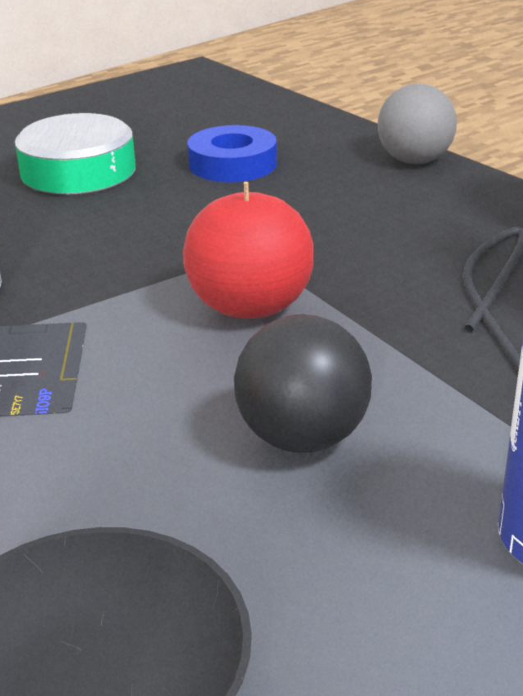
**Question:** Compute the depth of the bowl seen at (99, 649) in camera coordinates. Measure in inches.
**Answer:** approximately 14.5 in

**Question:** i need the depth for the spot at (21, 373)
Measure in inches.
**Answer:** approximately 20.8 in

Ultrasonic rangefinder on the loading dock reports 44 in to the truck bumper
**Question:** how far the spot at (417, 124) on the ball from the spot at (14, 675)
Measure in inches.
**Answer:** approximately 19.6 in

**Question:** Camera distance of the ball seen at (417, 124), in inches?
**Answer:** approximately 28.5 in

